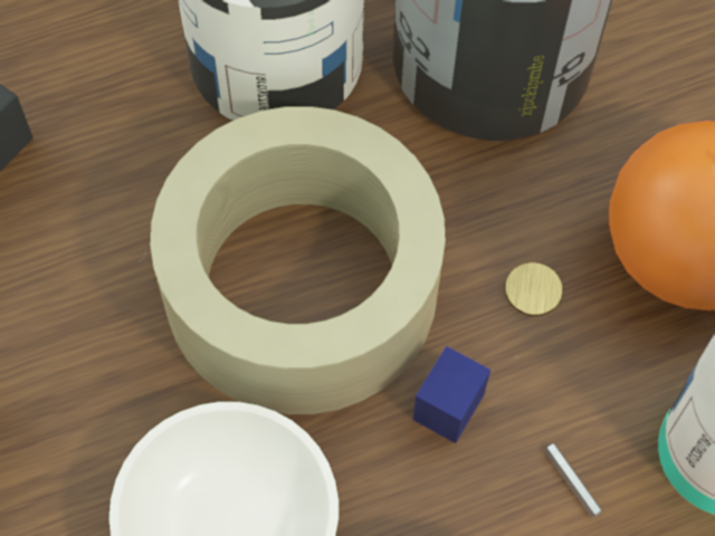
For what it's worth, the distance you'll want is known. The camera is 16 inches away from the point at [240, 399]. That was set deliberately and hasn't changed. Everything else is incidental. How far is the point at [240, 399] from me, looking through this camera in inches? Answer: 16 inches
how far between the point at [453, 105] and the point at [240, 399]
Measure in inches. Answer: 4.4 inches
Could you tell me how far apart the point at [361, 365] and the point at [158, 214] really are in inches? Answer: 2.8 inches
